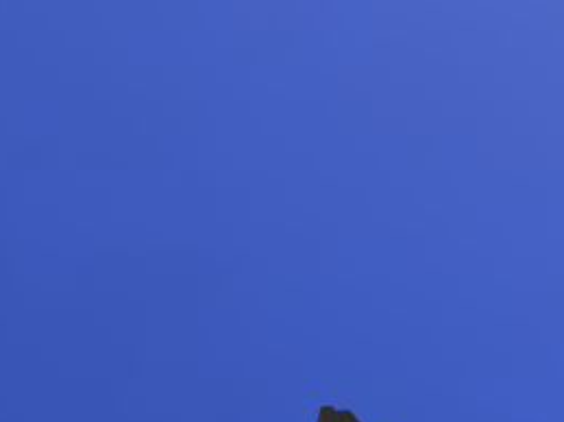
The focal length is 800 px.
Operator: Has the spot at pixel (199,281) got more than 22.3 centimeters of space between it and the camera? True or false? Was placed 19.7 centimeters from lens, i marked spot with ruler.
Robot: false
